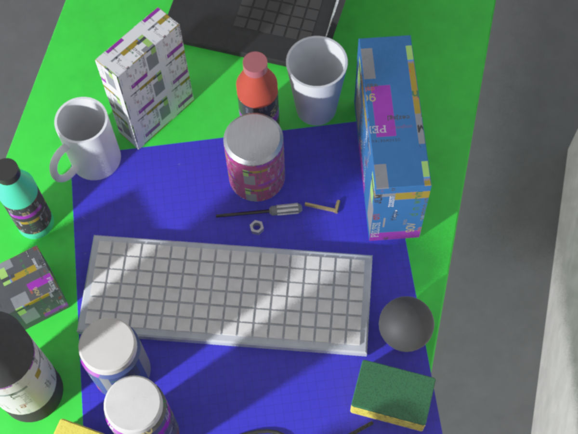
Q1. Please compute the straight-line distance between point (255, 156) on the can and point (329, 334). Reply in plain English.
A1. Somewhere around 0.236 m.

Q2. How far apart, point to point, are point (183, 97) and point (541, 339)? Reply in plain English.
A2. 1.128 m

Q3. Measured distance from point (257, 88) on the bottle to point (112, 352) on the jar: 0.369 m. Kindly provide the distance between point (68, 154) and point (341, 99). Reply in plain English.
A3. It comes to 0.376 m.

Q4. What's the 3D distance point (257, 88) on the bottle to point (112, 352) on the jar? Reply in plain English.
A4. 0.369 m, going by the figure you gave.

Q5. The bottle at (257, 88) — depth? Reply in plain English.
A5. Depth: 1.292 m.

